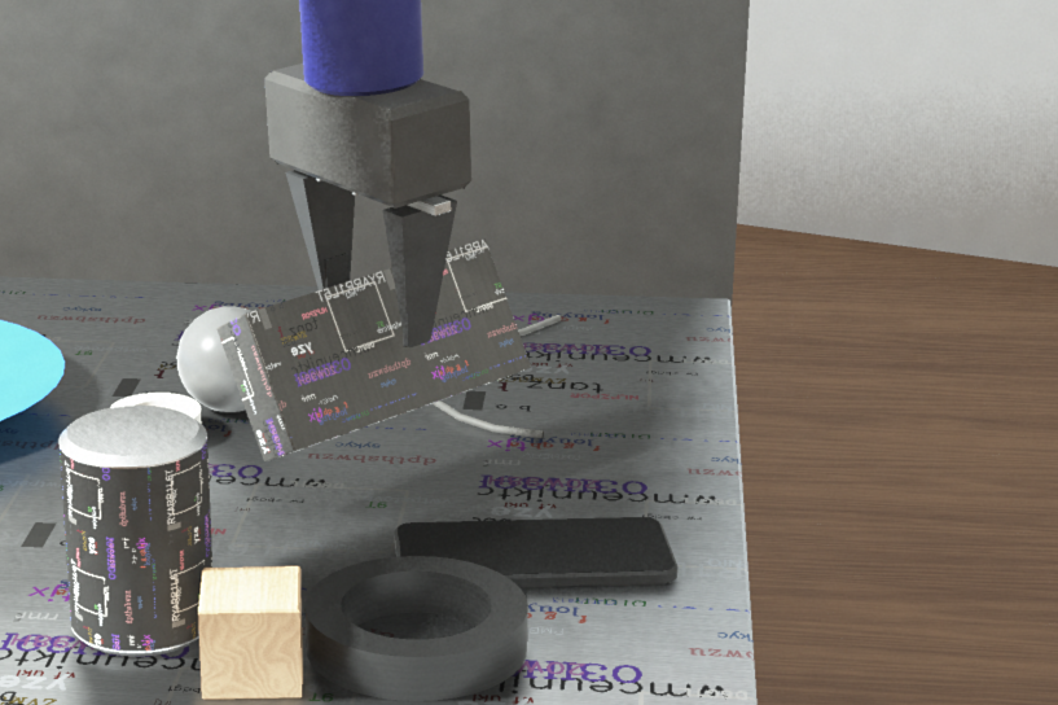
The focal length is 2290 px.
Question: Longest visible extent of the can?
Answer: approx. 12.6 cm

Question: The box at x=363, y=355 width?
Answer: approx. 8 cm

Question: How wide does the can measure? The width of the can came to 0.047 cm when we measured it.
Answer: About 7.2 cm, going by the photo. Is 0.047 cm a typo?

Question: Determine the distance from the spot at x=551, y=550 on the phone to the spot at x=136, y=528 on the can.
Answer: approx. 24.7 cm

